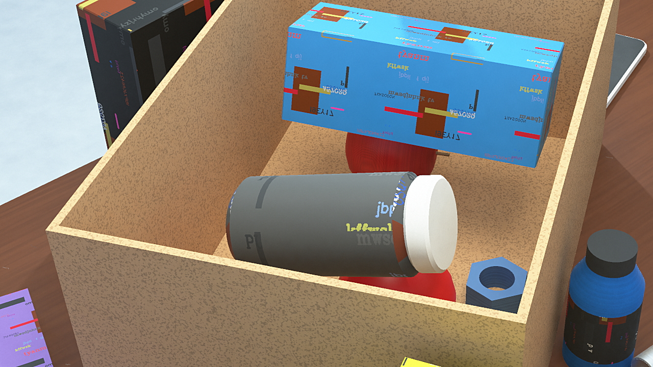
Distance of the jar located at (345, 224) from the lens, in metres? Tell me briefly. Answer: 0.649 m, roughly.
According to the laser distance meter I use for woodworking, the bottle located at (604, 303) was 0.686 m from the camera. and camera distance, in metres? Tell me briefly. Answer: Depth: 0.686 m.
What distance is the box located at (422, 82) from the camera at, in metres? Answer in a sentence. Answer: That's 0.756 m.
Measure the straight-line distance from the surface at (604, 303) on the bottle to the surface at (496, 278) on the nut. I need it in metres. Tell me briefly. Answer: Straight line: 0.114 m.
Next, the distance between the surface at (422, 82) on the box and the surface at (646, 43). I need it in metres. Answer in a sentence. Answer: It comes to 0.365 m.
